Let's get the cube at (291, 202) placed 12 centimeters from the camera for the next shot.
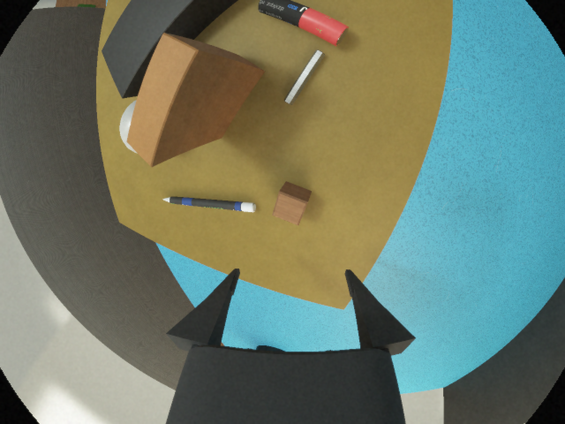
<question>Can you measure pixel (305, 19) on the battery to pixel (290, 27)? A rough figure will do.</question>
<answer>About 2 centimeters.</answer>
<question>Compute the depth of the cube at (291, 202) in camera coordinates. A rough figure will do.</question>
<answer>About 15 centimeters.</answer>
